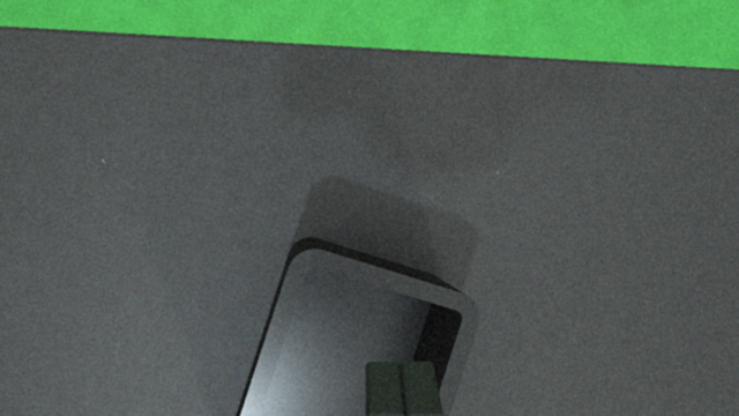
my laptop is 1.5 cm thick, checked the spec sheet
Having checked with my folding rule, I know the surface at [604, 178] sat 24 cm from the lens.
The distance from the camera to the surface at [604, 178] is 24 cm.
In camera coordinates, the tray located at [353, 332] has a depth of 23 cm.
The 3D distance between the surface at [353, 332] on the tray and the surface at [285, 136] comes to 8 cm.
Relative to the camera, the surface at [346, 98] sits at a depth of 22 cm.
